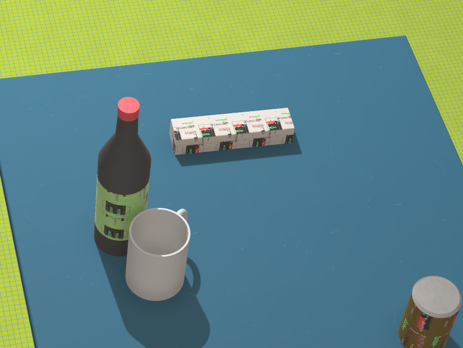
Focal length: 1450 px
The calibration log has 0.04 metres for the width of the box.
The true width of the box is 0.04 metres.
